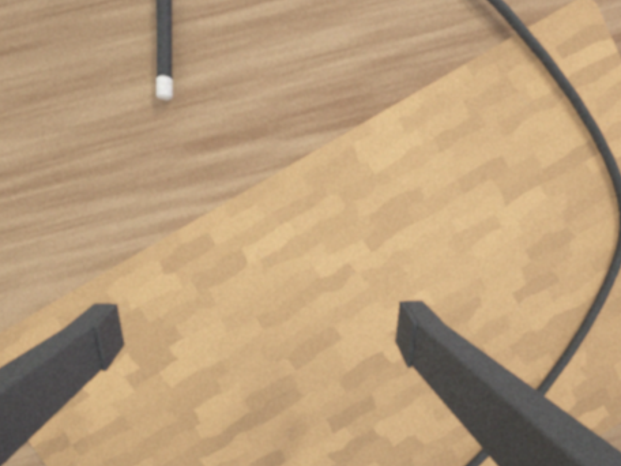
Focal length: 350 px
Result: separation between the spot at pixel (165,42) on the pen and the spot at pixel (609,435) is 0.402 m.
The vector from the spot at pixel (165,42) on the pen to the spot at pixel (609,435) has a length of 0.402 m.
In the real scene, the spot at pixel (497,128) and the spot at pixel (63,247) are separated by 0.287 m, point to point.
